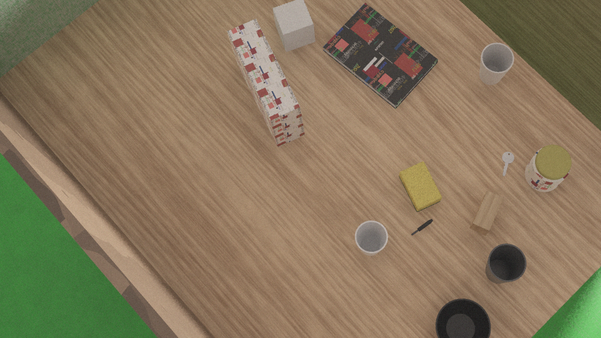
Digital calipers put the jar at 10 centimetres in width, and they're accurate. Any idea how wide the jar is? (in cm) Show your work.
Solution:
Real span = 10.0 cm, as given
So the width is 10.0 cm.
